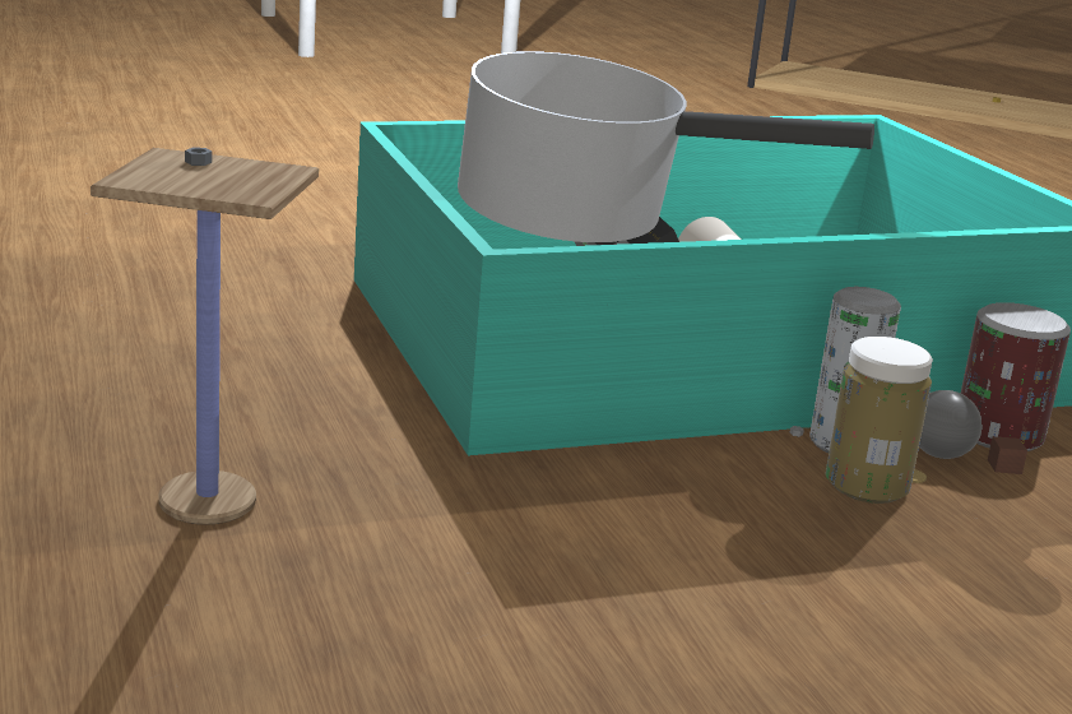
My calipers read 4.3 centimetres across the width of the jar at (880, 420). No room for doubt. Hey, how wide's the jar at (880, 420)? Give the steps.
Real span: about 4.3 cm (given)
There's nothing to calculate: the width is 4.3 cm.
